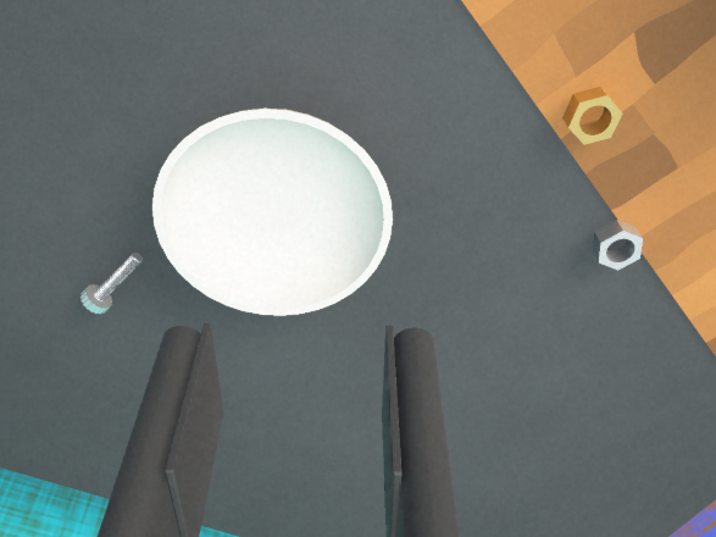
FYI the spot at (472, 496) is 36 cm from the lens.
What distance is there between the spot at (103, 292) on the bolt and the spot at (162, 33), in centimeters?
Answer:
10.2 cm
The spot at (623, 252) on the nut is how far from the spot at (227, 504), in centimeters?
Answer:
22.5 cm
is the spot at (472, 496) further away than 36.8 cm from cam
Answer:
nope
